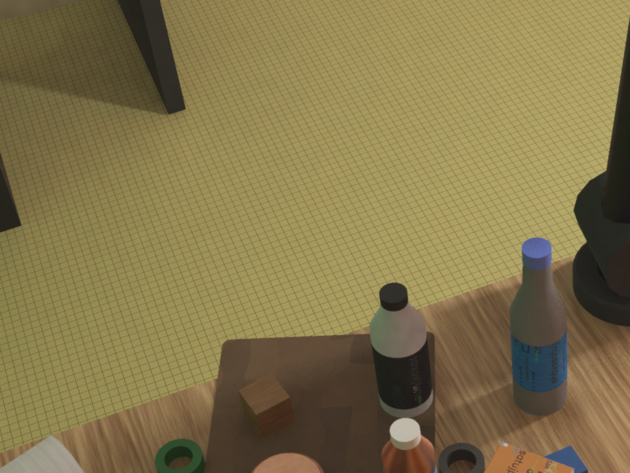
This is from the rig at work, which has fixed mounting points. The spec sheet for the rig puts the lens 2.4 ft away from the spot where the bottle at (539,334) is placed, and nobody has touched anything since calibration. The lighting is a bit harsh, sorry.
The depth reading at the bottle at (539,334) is 2.4 ft.
